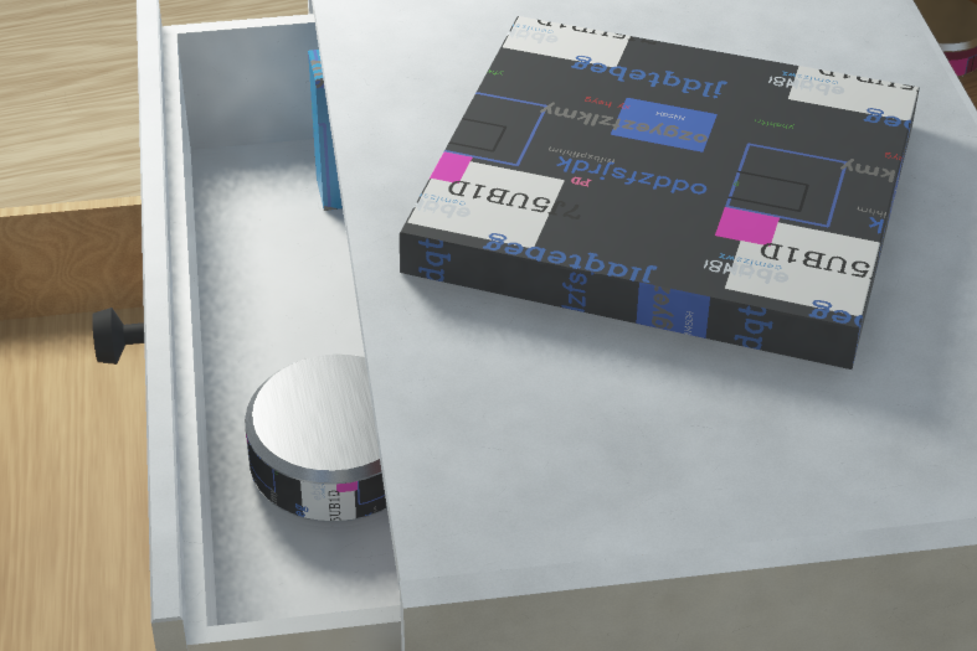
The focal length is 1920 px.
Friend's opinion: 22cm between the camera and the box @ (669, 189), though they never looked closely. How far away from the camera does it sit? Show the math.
Physical size ≈ 20.2 cm
Edges: (452, 135), (886, 228)
Size in the image = sqrt((886 - 452)^2 + (228 - 135)^2) = 444 px
Distance from the camera = focal length * physical size / size in the image = 1920 * 20.2 / 444 = 87.4 cm
